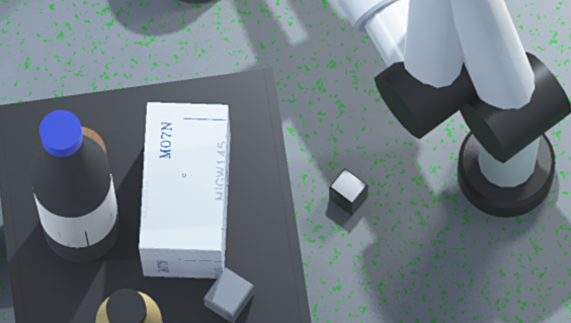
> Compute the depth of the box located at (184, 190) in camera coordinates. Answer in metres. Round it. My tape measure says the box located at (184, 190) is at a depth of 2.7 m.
2.7 m.
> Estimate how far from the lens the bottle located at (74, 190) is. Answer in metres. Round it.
2.6 m.
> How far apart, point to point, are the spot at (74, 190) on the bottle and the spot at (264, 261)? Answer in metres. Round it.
0.2 m.
